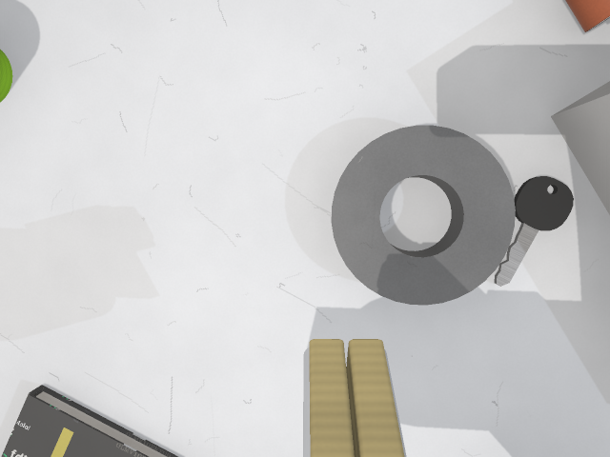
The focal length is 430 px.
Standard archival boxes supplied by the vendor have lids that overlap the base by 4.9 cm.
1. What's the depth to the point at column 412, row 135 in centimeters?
16.3 cm.
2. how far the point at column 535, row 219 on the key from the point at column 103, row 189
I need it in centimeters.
18.9 cm.
